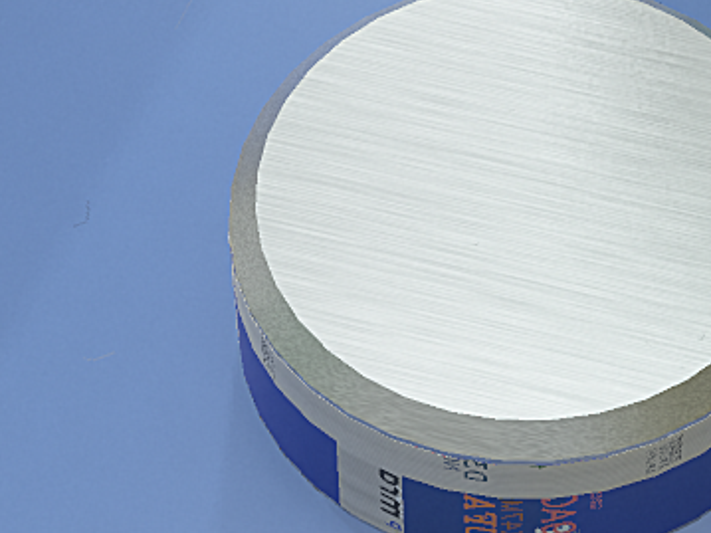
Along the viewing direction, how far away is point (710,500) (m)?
0.61 metres

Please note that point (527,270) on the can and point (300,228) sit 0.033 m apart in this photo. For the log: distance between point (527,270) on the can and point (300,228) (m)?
0.033 metres

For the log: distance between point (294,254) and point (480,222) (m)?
0.027 metres

